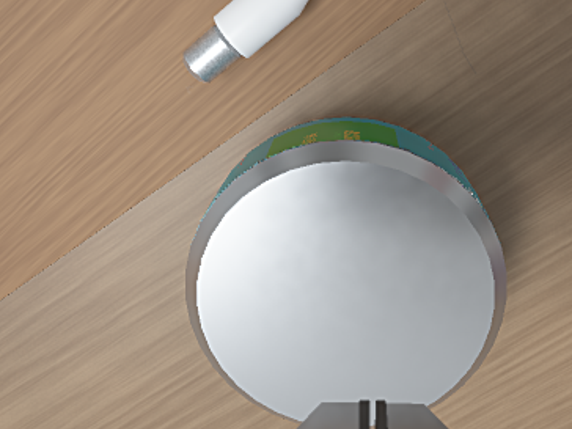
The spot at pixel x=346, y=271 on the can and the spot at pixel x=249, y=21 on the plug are 6.8 centimetres apart.
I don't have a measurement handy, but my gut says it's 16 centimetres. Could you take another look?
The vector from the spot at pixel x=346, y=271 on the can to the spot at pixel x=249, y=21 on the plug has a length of 6.8 centimetres.
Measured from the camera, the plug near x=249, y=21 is 17.9 centimetres away.
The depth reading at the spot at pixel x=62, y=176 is 21.2 centimetres.
